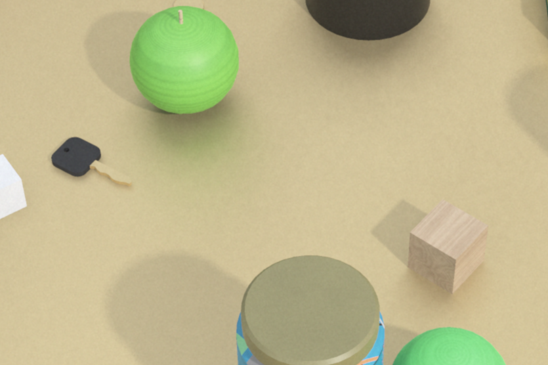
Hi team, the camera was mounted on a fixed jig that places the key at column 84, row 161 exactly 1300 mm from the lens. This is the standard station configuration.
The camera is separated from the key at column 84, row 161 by 1300 mm.
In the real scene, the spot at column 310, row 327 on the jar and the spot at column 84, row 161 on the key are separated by 347 mm, point to point.
